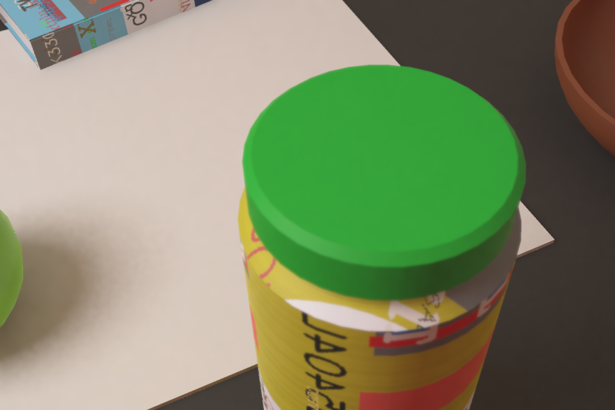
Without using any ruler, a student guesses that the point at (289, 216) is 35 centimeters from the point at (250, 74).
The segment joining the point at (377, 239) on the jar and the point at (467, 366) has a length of 5.4 centimeters.
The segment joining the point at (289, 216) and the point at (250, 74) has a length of 28 centimeters.
